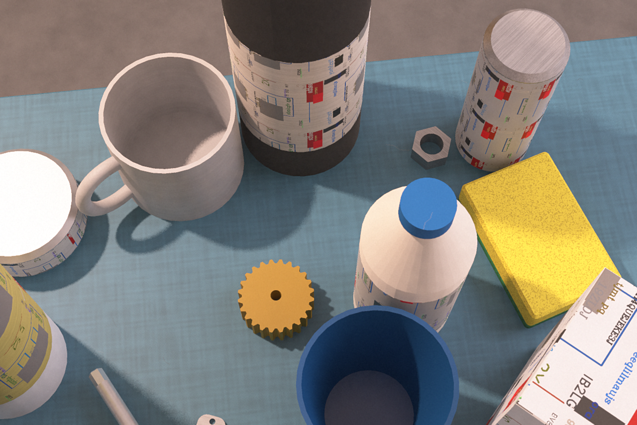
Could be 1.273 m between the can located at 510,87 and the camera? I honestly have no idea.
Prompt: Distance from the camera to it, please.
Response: 0.578 m, roughly.

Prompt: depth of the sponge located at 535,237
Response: 0.643 m or so.

